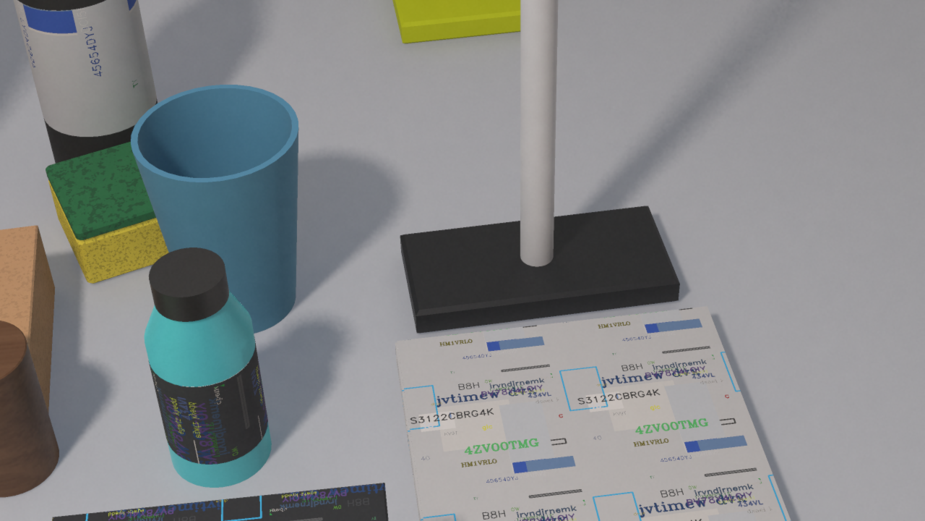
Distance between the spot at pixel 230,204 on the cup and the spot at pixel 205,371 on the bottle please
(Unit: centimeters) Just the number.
8.7
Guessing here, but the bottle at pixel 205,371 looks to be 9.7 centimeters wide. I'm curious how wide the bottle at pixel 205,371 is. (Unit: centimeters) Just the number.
4.3
